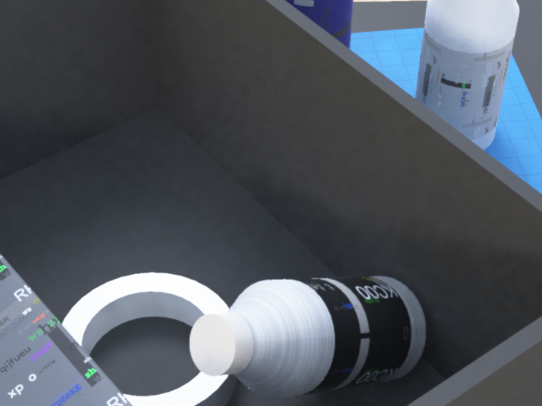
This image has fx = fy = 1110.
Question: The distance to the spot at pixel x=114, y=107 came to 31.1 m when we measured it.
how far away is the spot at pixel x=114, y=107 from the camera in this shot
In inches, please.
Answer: 31.1 m can't be right. It looks like about 31.1in.

